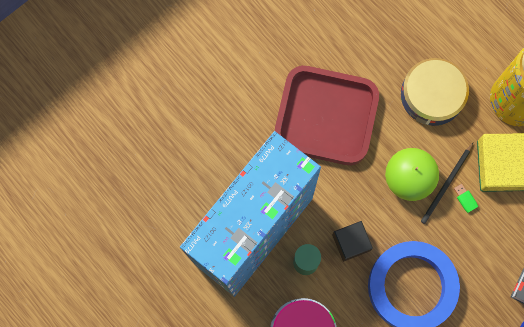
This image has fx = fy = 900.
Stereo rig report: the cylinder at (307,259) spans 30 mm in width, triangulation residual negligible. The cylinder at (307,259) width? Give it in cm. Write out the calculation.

Real size ≈ 3.0 cm, as given
Answer: 3.0 cm
